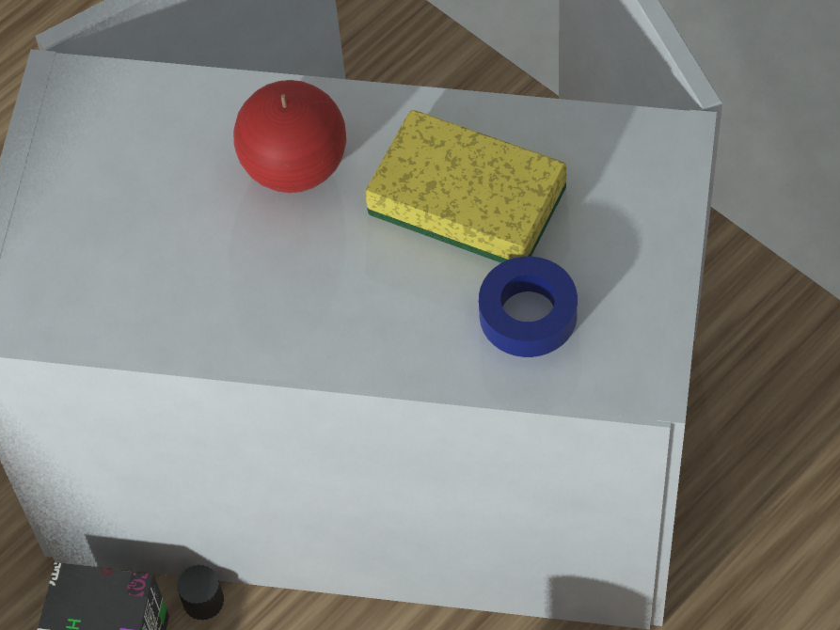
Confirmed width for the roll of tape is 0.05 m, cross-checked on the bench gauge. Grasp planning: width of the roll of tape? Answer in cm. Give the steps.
Real size: about 5.0 cm (as stated)
Answer: 5.0 cm
